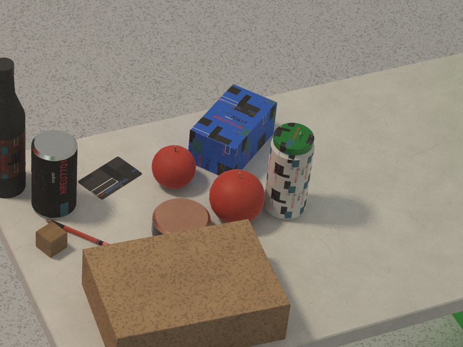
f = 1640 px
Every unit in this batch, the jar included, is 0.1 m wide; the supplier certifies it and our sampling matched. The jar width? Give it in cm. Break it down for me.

Actual size ≈ 10.0 cm (given)
There's nothing to calculate: the width is 10.0 cm.
